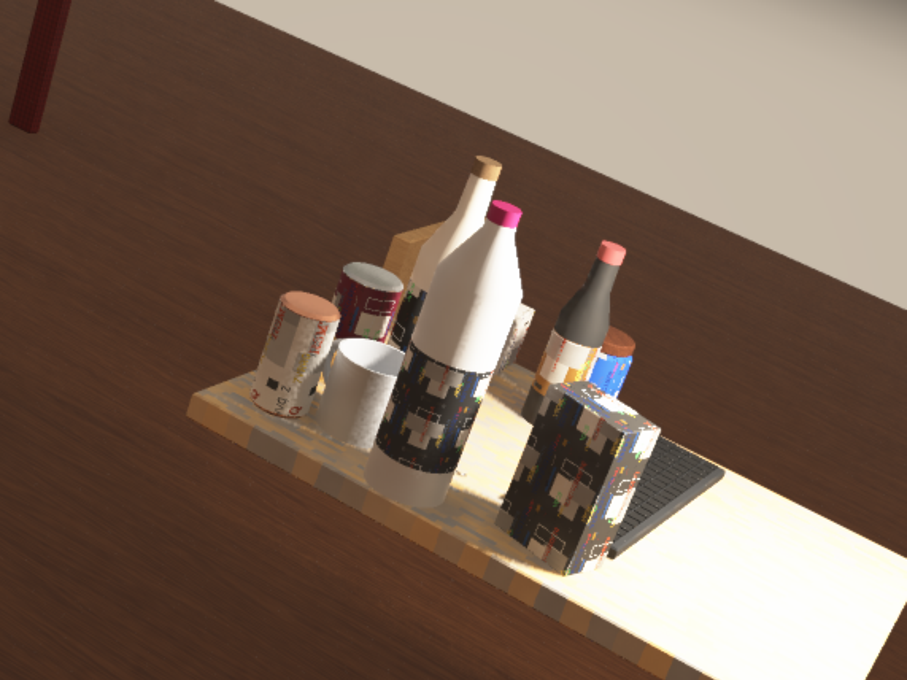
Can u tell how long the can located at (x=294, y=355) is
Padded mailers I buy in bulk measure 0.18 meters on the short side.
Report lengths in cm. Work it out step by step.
Distance from the camera ≈ 172.2 cm
Edge pixels: (274, 415), (314, 294)
Size in pixels = sqrt((314 - 274)^2 + (415 - 294)^2) = 127 px
Focal length ≈ 1640 px
Physical size = distance from the camera * size in pixels / focal length = 172.2 * 127 / 1640 = 13.3 cm
